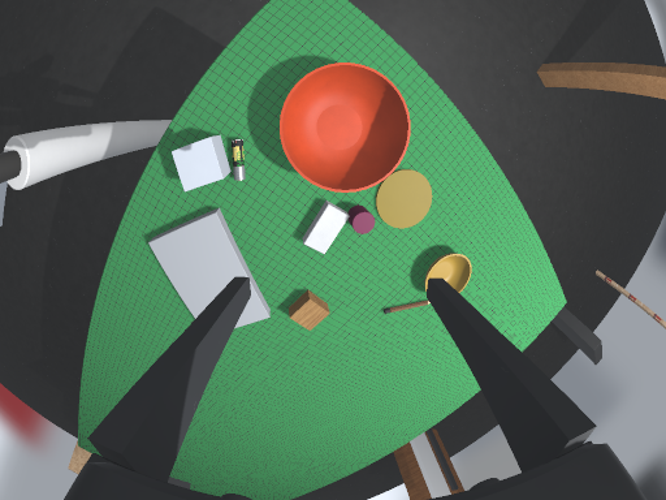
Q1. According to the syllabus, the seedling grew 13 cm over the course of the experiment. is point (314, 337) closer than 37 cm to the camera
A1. no

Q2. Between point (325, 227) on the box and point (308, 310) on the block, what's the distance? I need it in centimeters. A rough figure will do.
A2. About 13 cm.

